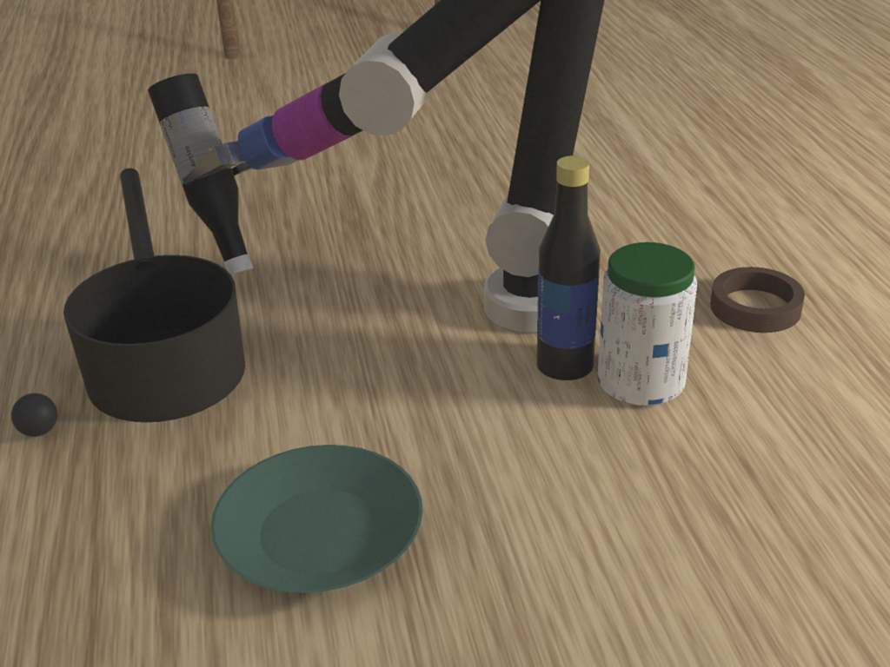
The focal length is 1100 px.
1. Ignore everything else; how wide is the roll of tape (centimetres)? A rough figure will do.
10 cm
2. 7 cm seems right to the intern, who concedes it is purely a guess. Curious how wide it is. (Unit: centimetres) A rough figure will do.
10 cm
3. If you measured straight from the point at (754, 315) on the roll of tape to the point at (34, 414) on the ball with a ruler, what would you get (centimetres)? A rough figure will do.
74 cm
